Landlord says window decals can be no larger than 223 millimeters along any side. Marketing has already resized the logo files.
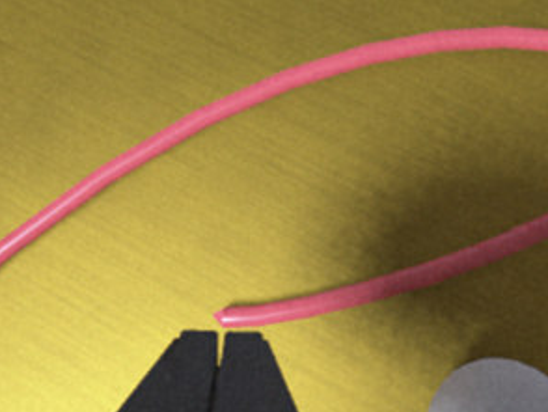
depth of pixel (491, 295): 221 millimeters
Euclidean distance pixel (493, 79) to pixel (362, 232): 65 millimeters
